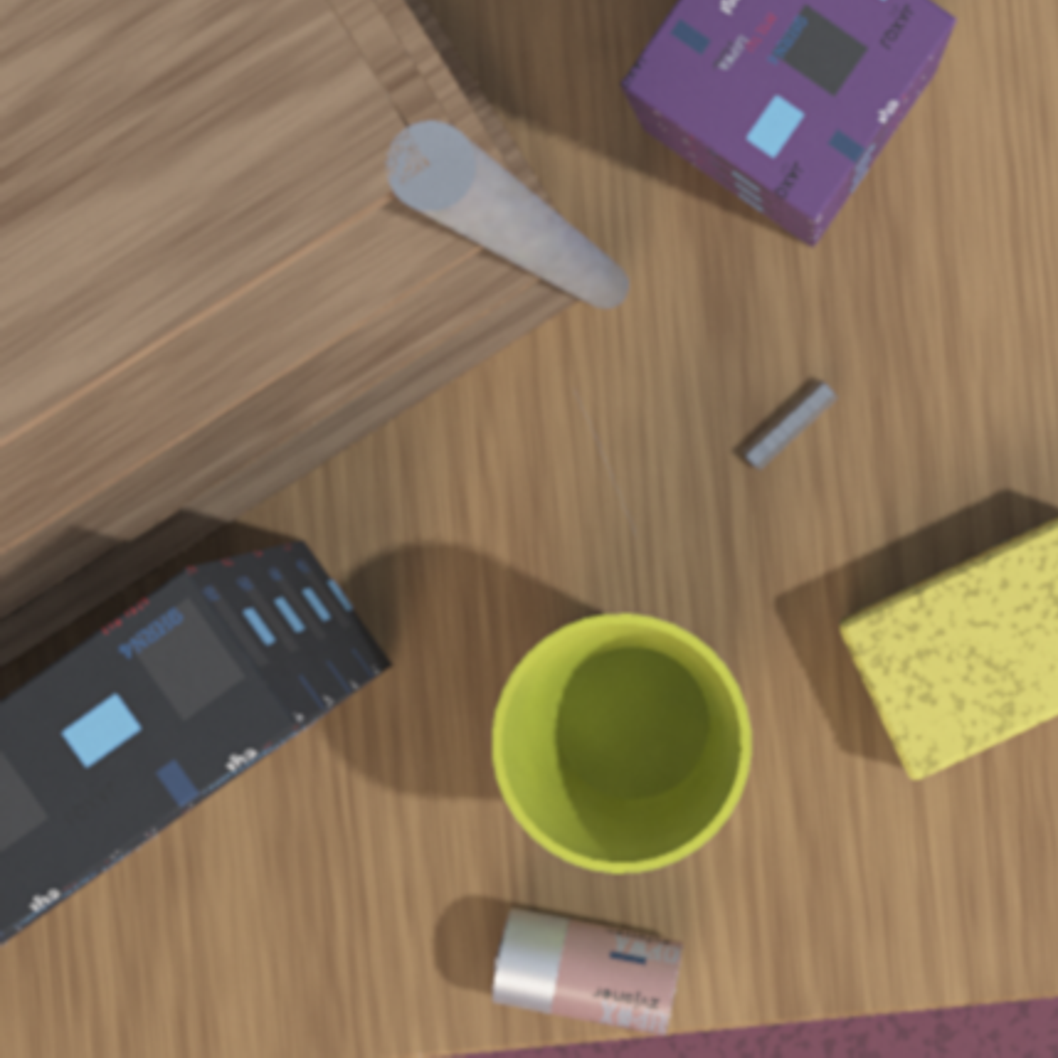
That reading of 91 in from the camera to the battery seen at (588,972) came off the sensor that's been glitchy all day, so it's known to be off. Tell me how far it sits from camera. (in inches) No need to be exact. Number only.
53
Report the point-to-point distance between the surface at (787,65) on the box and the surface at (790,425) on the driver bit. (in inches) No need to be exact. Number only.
8
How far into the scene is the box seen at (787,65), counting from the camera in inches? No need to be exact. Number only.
46
